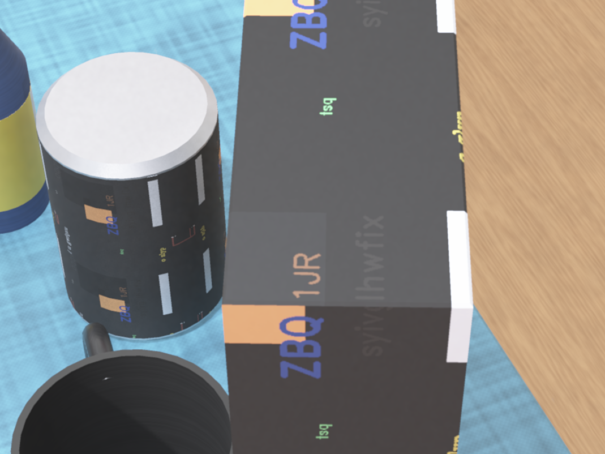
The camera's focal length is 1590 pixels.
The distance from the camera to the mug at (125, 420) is 24.5 inches.
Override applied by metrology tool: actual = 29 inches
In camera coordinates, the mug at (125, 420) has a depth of 29 inches.
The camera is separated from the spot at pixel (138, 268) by 30.8 inches.
